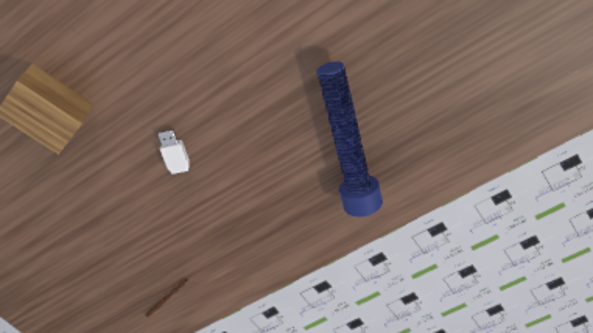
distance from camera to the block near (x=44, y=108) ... 395 mm
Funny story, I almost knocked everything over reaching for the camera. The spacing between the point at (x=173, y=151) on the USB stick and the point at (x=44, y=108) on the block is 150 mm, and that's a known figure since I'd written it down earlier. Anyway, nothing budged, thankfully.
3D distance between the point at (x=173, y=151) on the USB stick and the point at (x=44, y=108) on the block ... 150 mm
